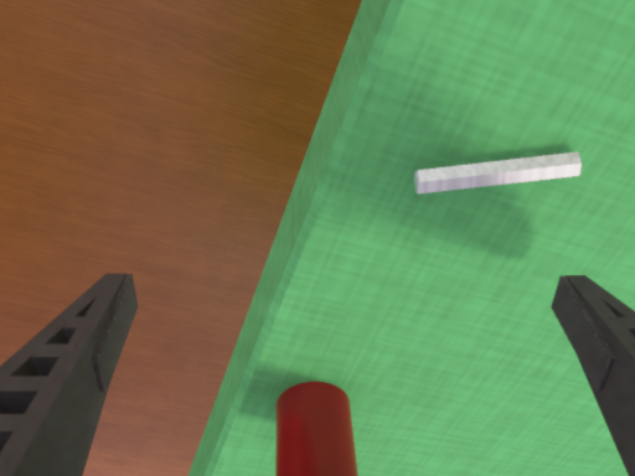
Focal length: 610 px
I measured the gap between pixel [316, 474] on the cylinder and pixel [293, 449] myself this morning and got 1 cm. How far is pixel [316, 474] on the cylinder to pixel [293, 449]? According to the information above, 1 cm.
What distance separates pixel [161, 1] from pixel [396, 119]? Straight line: 63.2 cm.
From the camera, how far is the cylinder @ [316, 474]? Depth: 14 cm.
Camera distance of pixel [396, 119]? The camera is 12 cm from pixel [396, 119].
